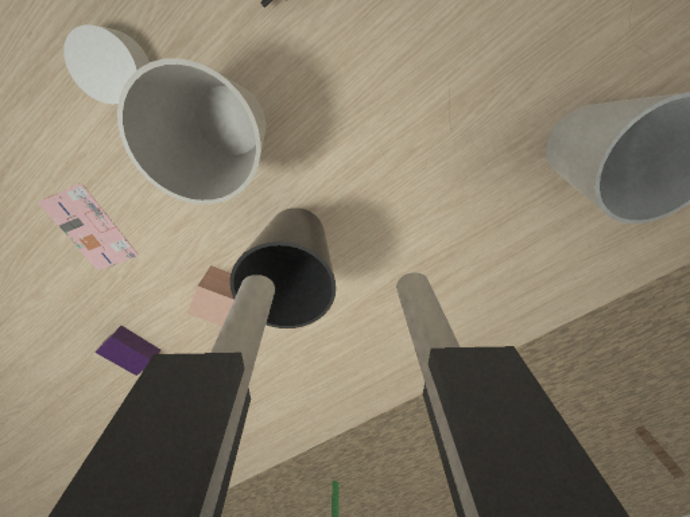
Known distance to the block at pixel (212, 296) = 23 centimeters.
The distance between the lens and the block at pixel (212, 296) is 23 centimeters.
